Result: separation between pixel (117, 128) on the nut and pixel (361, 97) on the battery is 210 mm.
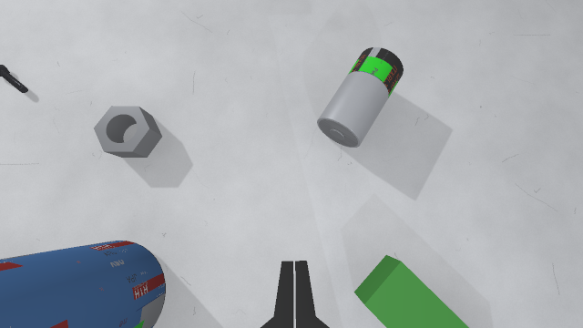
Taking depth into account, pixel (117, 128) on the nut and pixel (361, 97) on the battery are 210 mm apart.
